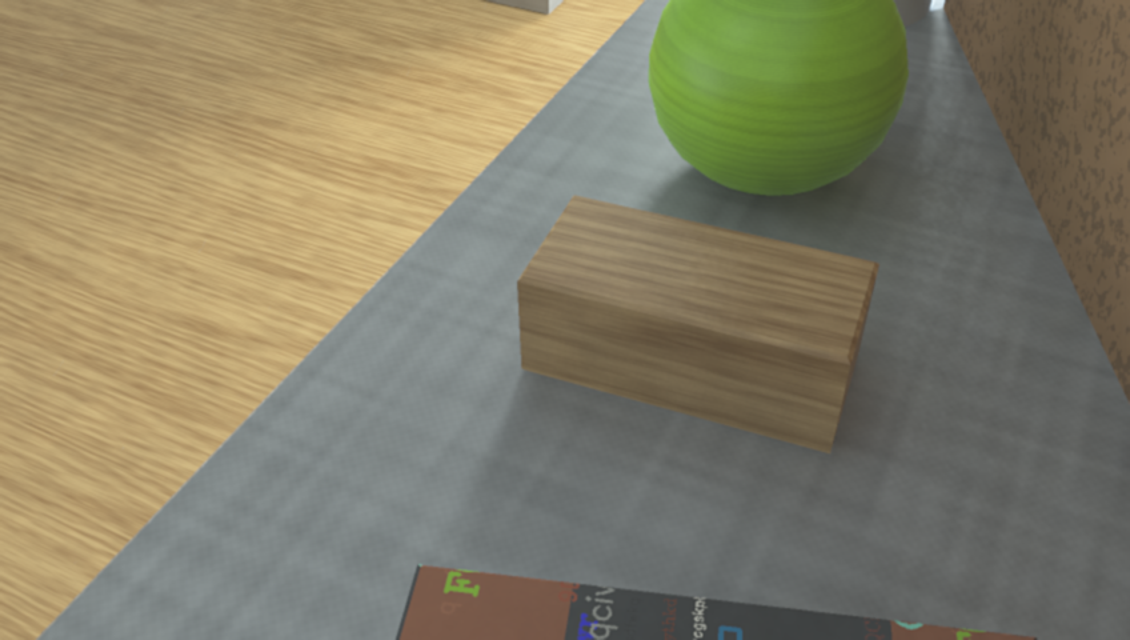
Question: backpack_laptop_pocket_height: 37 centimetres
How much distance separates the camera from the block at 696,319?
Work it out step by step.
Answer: Physical span ≈ 3.8 cm
Endpoints: (663, 406), (712, 226)
Span in the image = √((712 − 663)² + (406 − 226)²) = 187 px
Focal length ≈ 1090 px
Distance from the camera = focal length × physical span ÷ span in the image = 1090 × 3.8 ÷ 187 = 22.1 cm
